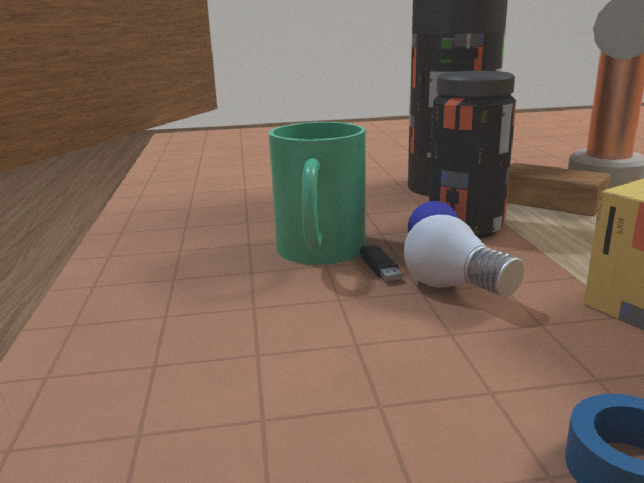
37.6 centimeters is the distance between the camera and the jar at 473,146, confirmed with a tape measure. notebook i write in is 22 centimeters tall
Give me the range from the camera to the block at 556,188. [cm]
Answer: 44.9 centimetres
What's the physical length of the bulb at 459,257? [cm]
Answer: 6.5 centimetres
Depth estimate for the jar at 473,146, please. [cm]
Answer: 37.6 centimetres
